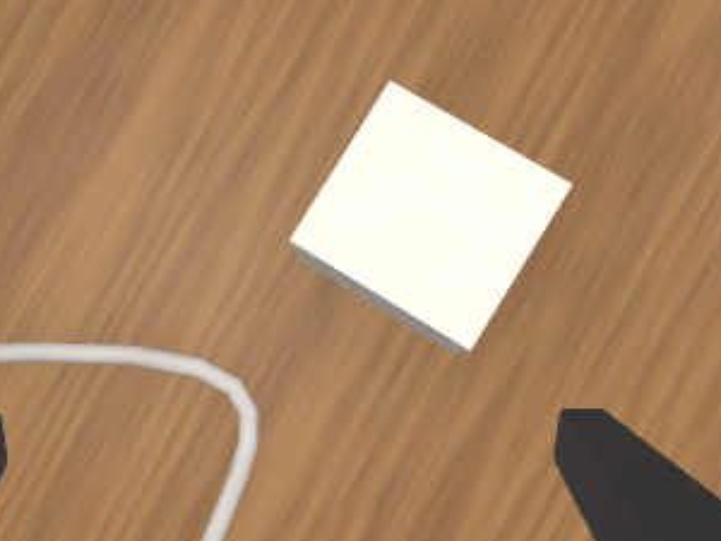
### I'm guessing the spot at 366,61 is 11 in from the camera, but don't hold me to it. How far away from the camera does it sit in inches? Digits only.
9.5

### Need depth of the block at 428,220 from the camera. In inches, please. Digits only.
7.8

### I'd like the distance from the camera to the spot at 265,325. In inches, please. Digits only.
9.1

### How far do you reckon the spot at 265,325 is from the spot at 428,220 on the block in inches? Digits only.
2.4

